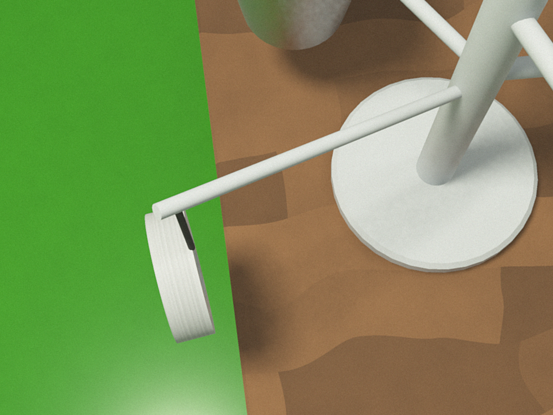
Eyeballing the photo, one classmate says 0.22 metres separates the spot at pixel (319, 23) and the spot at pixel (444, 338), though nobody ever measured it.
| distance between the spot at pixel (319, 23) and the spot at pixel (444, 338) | 0.2 metres |
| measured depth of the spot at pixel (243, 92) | 0.56 metres |
